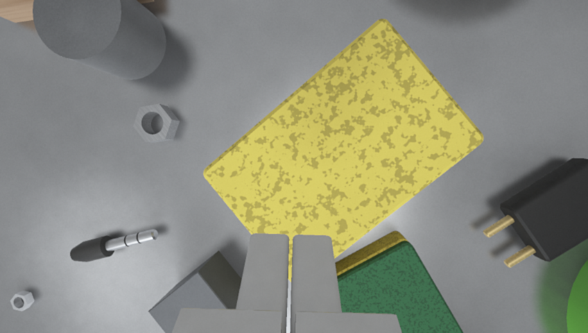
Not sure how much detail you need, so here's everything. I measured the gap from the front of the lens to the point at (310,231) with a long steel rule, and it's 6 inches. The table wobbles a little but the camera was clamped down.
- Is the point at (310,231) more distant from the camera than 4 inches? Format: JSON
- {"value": true}
